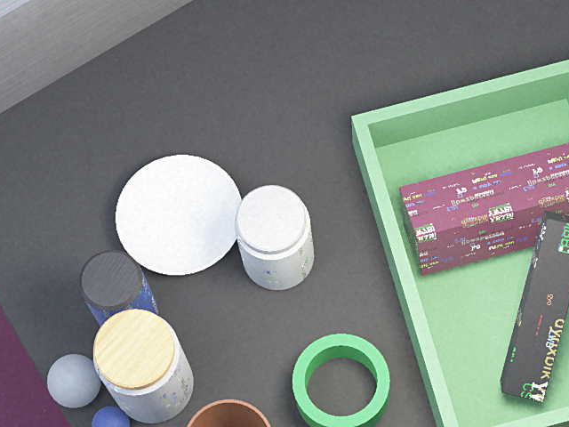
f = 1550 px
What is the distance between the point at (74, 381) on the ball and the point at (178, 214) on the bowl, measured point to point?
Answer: The distance is about 0.23 m.
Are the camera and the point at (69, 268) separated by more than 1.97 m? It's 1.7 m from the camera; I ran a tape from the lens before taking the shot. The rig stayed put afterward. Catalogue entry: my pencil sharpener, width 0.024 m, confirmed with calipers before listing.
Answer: No
